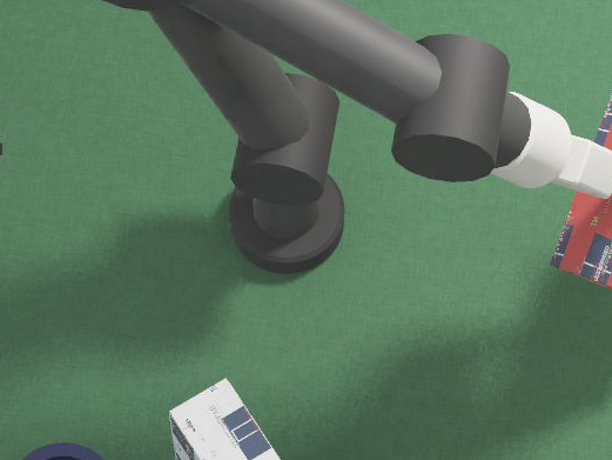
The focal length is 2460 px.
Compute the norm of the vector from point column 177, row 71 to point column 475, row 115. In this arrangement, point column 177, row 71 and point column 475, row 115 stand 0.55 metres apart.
0.55 metres.
